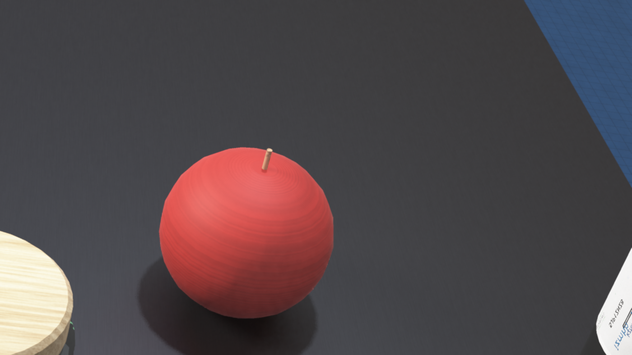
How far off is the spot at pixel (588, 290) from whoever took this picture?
0.689m.
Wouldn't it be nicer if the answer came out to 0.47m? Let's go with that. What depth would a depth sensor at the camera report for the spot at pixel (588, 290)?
0.689m.
